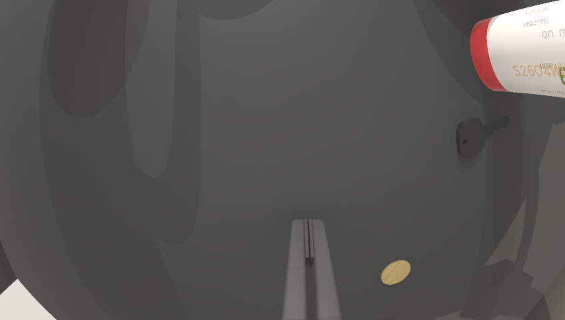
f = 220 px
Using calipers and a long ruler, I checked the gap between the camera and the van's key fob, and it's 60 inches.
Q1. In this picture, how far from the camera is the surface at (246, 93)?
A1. 4 inches.

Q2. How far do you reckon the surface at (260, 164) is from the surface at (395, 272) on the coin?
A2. 4.5 inches.

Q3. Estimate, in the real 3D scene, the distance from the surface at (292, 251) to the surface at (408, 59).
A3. 4.3 inches.

